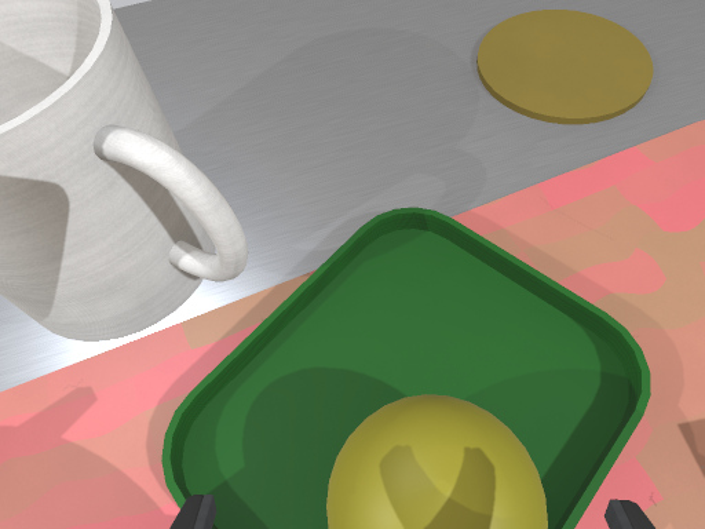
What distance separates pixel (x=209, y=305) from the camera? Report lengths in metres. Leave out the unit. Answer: 0.213
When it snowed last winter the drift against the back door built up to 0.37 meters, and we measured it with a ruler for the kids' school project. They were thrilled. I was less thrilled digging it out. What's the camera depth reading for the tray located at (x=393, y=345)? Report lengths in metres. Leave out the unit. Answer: 0.194
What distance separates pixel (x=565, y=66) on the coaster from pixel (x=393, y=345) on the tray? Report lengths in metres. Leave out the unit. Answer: 0.178
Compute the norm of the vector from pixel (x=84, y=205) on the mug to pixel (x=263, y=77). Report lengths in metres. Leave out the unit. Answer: 0.162
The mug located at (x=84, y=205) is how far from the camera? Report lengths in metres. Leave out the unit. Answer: 0.152
